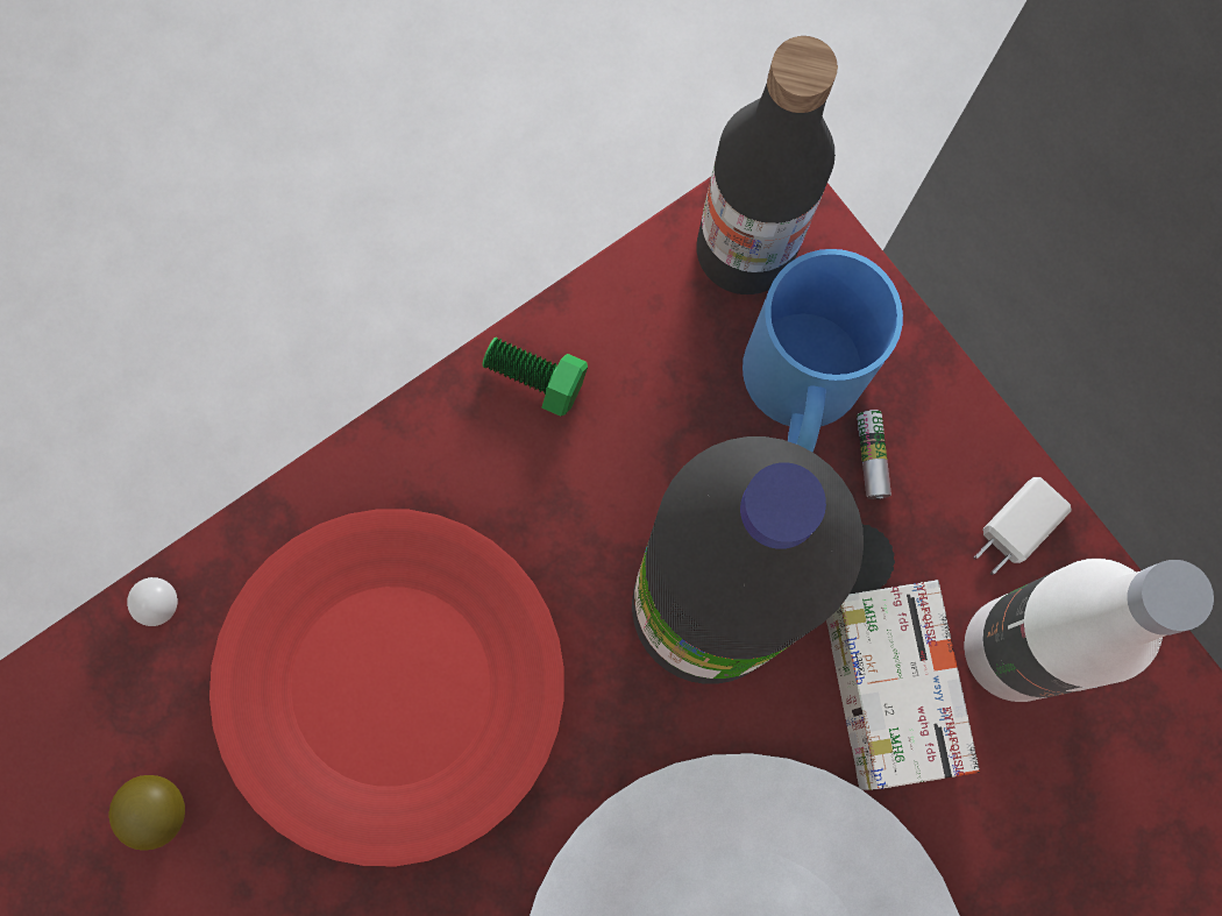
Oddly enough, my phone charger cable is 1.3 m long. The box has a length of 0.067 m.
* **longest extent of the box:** 0.067 m.
